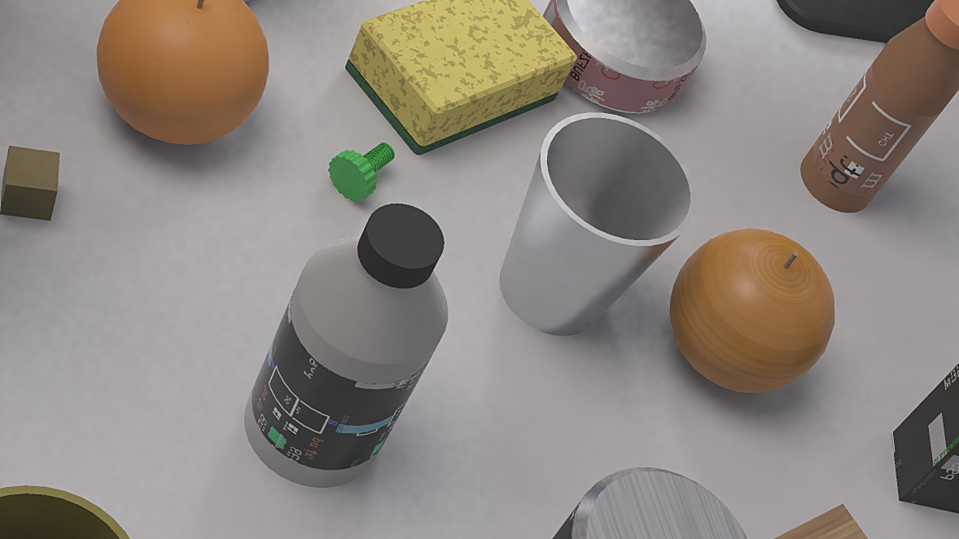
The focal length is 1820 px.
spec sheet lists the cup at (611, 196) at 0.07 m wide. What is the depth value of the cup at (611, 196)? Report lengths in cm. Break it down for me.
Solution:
Physical span = 7.0 cm (from the question)
Edges: (522, 204), (663, 251)
Span in the image = sqrt((663 - 522)**2 + (251 - 204)**2) = 149 px
Distance = focal length * physical span / span in the image = 1820 * 7.0 / 149 = 85.5 cm
